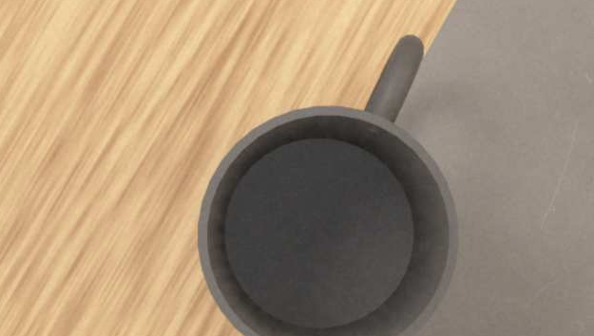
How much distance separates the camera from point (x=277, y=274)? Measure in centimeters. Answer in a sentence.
It's 47 centimeters away.

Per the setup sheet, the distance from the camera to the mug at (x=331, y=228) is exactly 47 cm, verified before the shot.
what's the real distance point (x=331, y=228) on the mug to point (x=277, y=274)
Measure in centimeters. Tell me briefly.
Straight line: 2.9 centimeters.

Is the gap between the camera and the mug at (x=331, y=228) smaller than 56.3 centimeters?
Yes

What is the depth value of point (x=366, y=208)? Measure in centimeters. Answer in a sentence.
The depth is 47 centimeters.

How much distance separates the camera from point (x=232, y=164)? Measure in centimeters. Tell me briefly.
37.6 centimeters.

